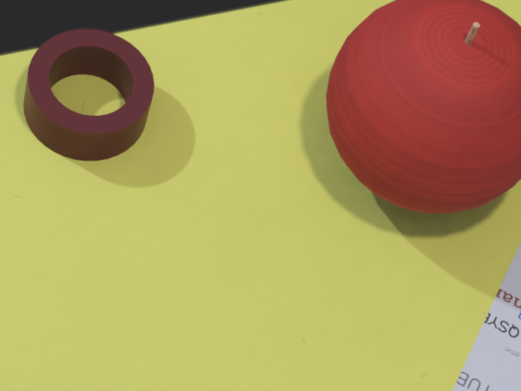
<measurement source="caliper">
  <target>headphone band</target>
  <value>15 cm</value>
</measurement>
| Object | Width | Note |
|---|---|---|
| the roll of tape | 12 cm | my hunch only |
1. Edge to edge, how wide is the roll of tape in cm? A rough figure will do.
5 cm
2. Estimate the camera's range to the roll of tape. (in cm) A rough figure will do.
67 cm
